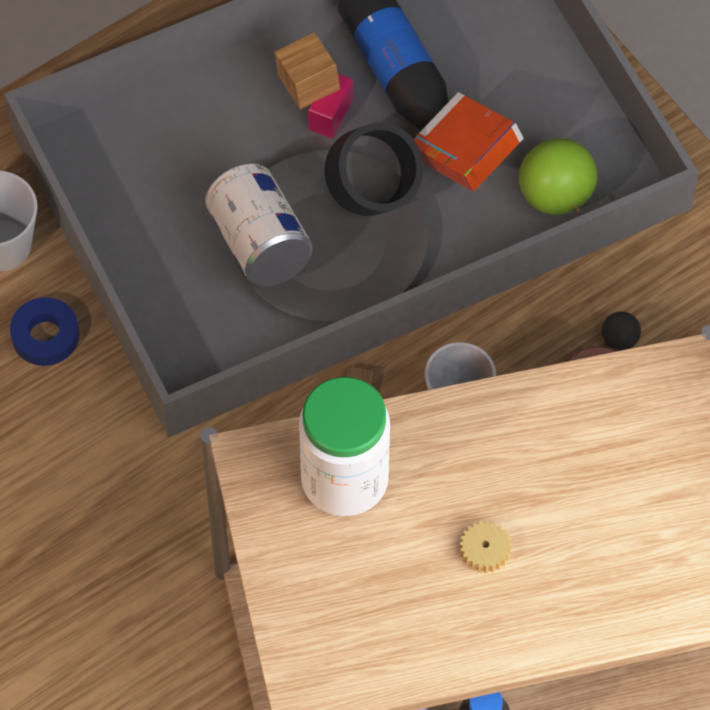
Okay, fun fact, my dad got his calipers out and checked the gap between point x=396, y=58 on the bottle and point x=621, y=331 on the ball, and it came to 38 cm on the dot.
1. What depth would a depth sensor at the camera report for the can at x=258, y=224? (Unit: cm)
294 cm from the camera.
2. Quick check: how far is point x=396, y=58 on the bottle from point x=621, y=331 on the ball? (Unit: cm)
Straight line: 38 cm.
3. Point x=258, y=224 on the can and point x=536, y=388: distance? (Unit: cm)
It comes to 43 cm.
